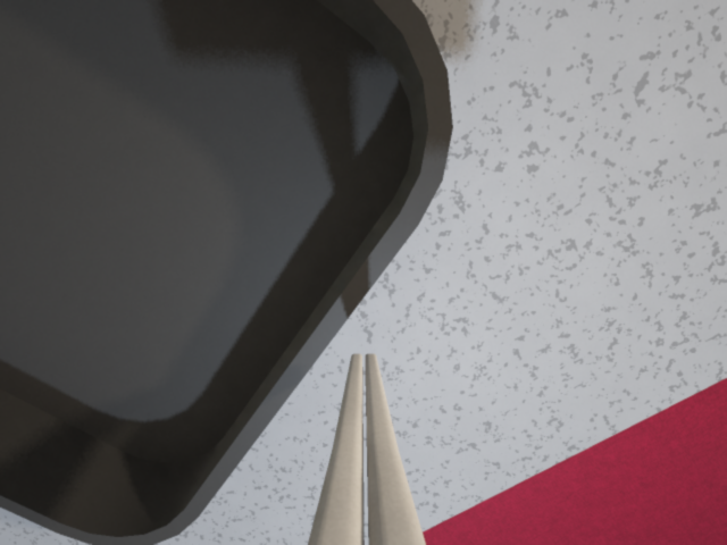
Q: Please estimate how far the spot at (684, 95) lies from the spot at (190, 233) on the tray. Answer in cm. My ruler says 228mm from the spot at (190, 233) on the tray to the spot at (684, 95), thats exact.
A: 22.8 cm
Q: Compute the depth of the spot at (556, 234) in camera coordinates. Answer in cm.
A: 17 cm
